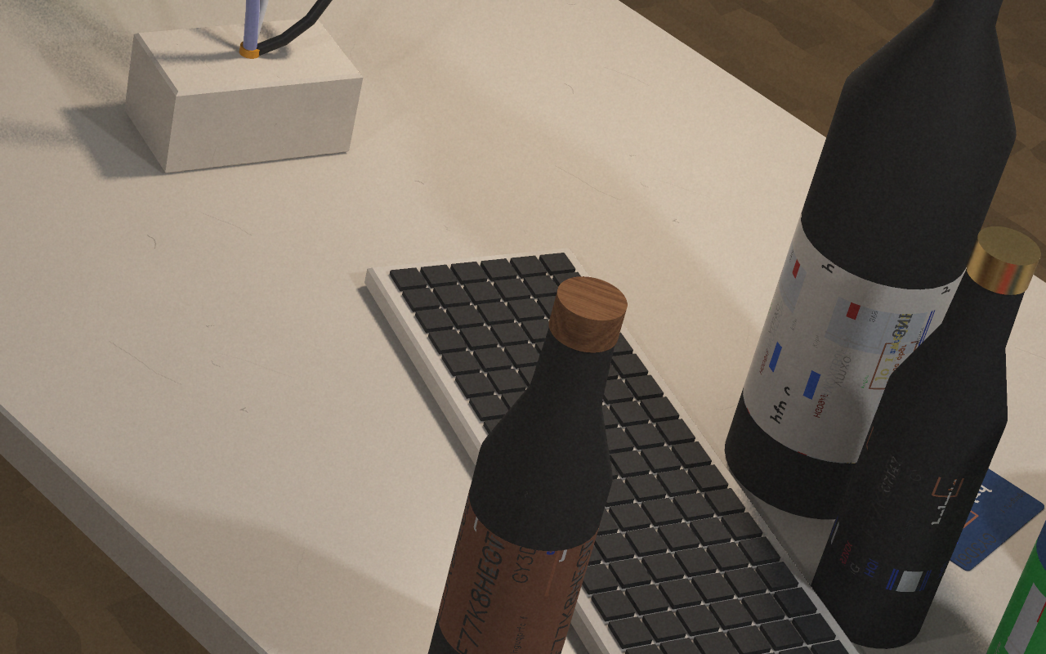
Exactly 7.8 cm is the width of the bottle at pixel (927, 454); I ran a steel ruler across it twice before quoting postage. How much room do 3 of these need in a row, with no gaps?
It works out to 23.4 cm.
